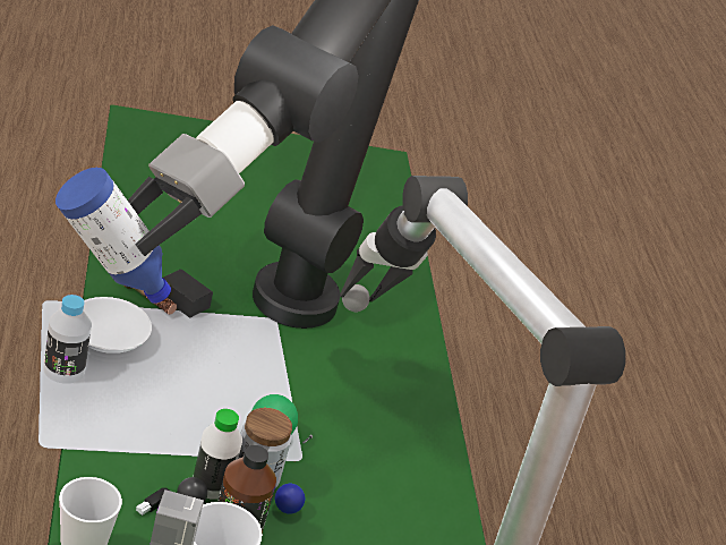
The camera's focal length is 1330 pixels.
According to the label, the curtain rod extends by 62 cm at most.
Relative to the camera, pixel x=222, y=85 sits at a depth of 436 cm.
